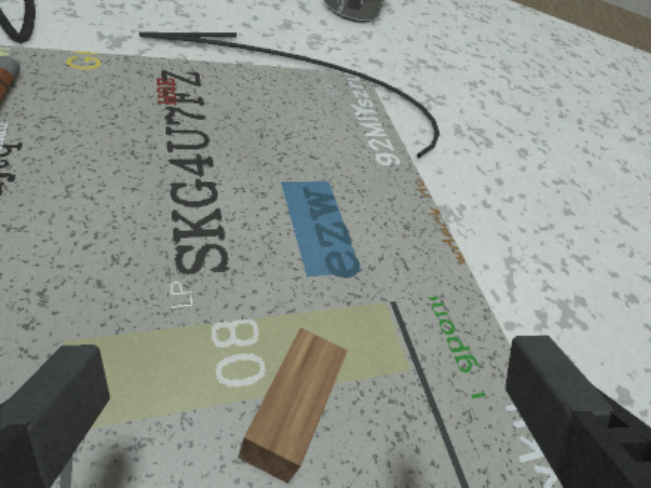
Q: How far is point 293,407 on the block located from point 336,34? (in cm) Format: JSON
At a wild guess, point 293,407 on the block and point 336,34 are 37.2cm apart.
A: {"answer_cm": 32.2}
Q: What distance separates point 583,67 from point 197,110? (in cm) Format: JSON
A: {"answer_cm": 40.3}
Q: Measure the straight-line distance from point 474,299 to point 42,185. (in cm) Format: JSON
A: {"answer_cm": 21.3}
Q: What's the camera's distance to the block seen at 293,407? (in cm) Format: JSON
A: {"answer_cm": 14.6}
